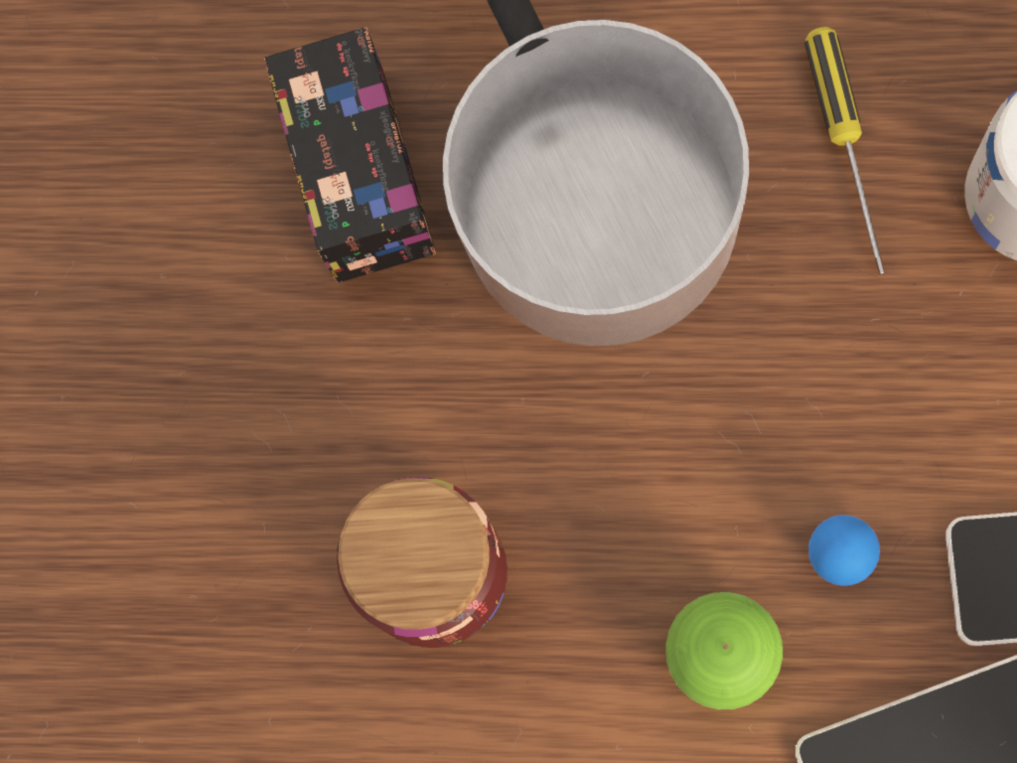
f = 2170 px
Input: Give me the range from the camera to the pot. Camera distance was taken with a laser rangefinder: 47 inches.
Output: 47 inches.
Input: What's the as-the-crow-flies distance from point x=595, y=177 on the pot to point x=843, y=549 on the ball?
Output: Approx. 9.8 inches.
